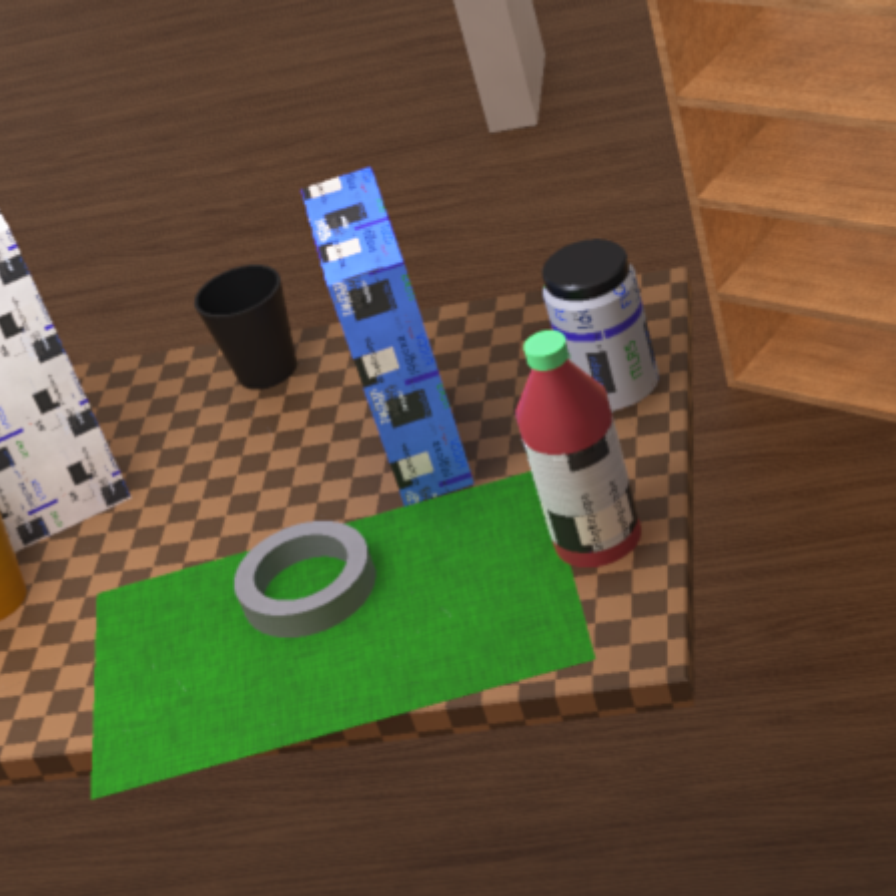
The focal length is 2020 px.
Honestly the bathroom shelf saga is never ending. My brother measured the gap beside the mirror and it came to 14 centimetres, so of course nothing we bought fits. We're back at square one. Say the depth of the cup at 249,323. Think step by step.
Actual span ≈ 11.1 cm
Endpoints: (233, 270), (257, 390)
Apparent span = √((257 − 233)² + (390 − 270)²) = 122 px
Depth = focal length × actual span / apparent span = 2020 × 11.1 / 122 = 183.8 cm
